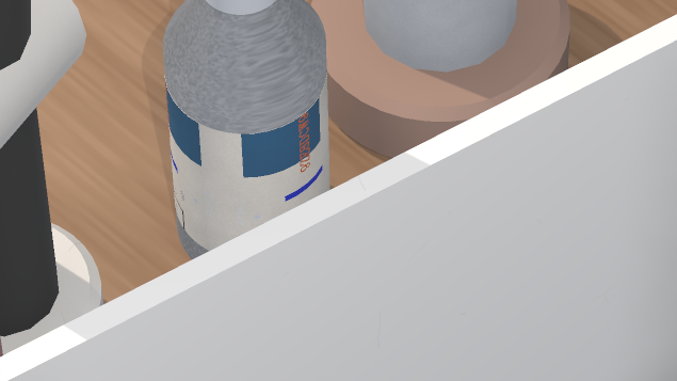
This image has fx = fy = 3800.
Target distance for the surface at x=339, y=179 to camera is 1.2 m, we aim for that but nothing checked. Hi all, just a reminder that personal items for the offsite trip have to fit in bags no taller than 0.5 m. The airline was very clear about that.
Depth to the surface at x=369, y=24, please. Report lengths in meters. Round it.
1.5

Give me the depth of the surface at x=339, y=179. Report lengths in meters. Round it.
1.5

